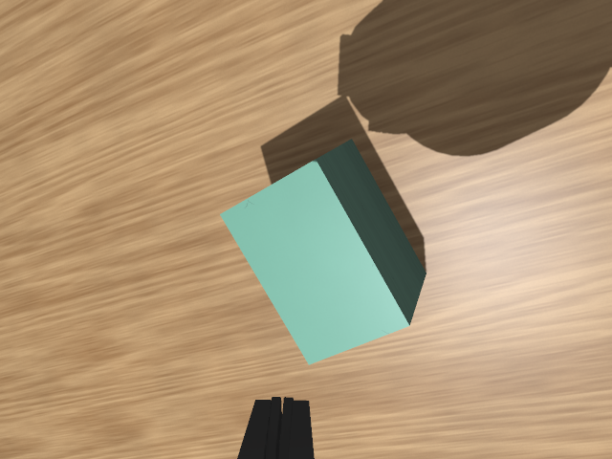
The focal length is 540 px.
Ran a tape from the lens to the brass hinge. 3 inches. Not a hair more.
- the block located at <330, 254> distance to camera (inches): 10
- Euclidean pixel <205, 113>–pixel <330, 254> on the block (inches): 5
